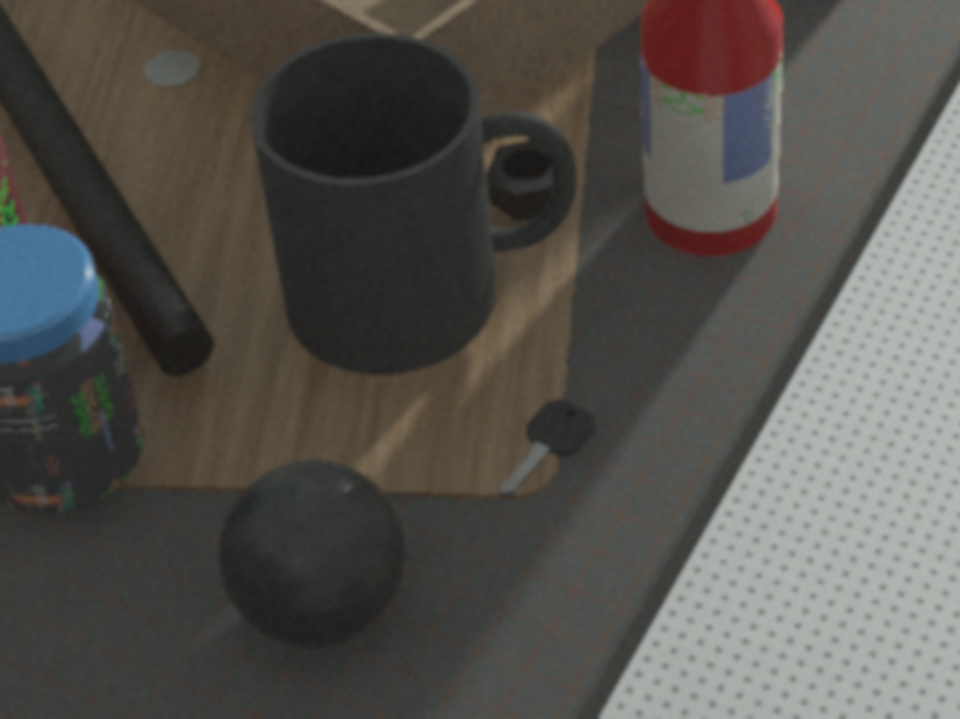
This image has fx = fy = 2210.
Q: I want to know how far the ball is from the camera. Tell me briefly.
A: I'd say 75.8 centimeters.
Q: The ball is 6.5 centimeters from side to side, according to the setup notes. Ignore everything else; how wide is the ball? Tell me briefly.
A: 6.5 centimeters, as you mentioned.
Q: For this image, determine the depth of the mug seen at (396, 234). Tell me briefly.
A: 84 centimeters.
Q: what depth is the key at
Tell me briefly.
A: The camera is 86.2 centimeters from the key.
